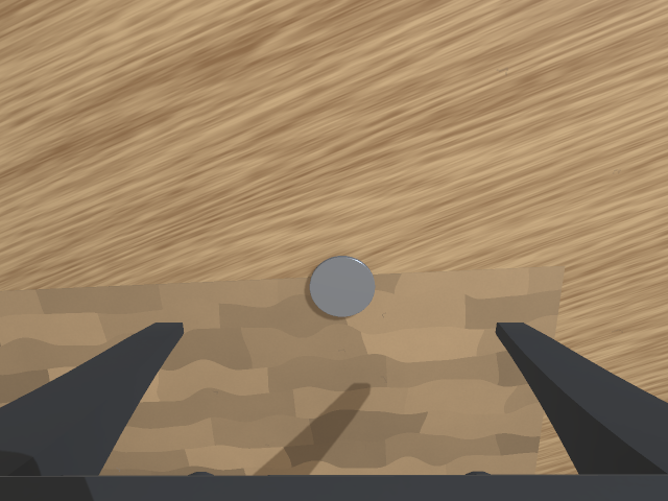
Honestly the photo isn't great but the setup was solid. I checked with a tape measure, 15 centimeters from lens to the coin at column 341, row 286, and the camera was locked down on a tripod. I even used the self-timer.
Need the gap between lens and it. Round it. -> According to the information above, 15 centimeters.
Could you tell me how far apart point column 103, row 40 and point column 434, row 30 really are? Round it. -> I get 10 centimeters.
